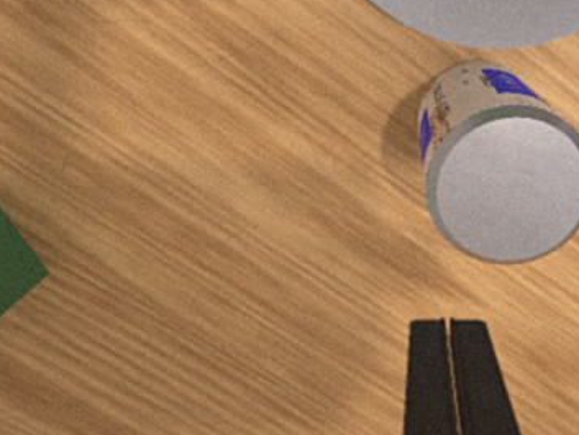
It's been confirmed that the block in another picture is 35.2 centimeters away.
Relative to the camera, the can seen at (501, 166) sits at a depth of 23.3 centimeters.
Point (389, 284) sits 39.4 centimeters from the camera.
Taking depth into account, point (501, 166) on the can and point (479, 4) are 12.2 centimeters apart.
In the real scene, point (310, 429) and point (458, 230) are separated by 24.7 centimeters, point to point.
